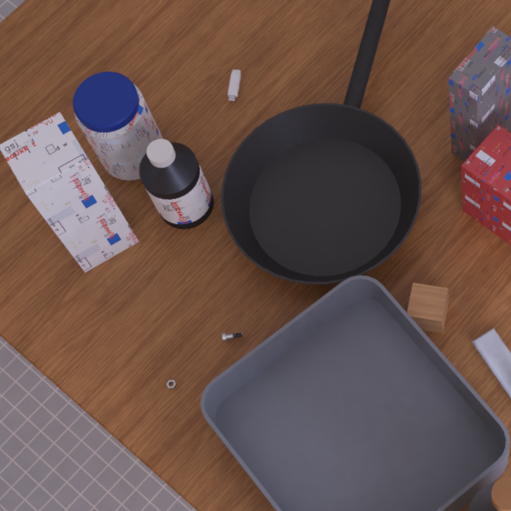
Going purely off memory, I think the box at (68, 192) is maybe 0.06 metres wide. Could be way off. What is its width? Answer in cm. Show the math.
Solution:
Depth ≈ 138.5 cm
Edges: (39, 211), (98, 175)
Size in pixels = sqrt((98 - 39)^2 + (211 - 175)^2) = 69 px
Focal length ≈ 1280 px
Actual size = depth * size in pixels / focal length = 138.5 * 69 / 1280 = 7.5 cm
